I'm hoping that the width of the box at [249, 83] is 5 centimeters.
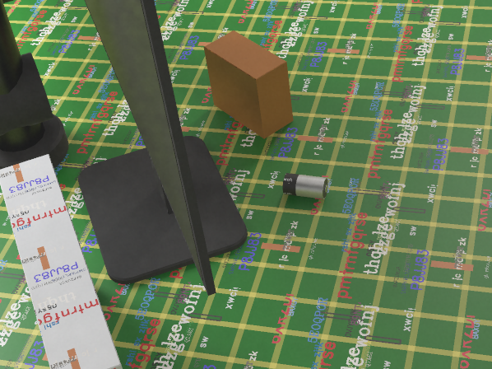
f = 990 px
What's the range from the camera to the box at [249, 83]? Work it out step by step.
True span ~ 13.7 cm
Edge pixels: (204, 52), (292, 111)
Apparent span = sqrt((292 - 204)**2 + (111 - 52)**2) = 106 px
Depth = focal length * true span / apparent span = 990 * 13.7 / 106 = 128.0 cm
